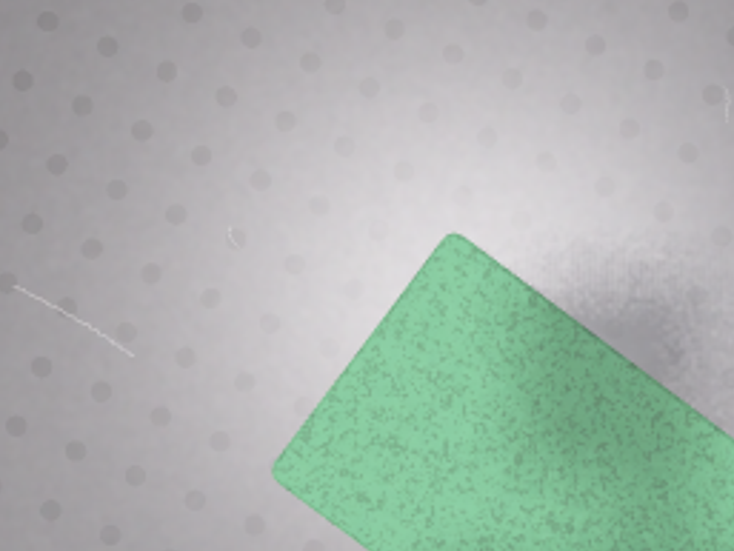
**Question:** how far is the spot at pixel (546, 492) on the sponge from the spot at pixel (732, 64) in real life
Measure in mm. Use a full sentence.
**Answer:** Going straight from the spot at pixel (546, 492) on the sponge to the spot at pixel (732, 64) covers 120 millimeters.

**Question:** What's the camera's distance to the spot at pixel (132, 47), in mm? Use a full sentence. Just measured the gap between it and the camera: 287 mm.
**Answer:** The range from the camera to the spot at pixel (132, 47) is 287 millimeters.

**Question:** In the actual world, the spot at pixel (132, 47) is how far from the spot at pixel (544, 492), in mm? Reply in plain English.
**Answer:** Straight-line distance, the spot at pixel (132, 47) to the spot at pixel (544, 492): 156 millimeters.

